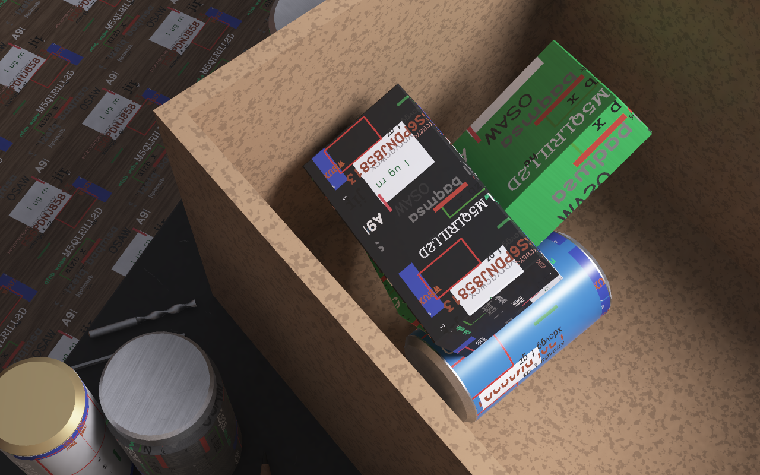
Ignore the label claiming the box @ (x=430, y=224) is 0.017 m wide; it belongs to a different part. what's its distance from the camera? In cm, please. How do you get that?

Real span ≈ 7.3 cm
Opposite edges: (377, 266), (480, 180)
Apparent span = √((480 - 377)² + (266 - 180)²) = 134 px
Focal length ≈ 1080 px
Depth = focal length · real span / apparent span = 1080 · 7.3 / 134 = 58.8 cm
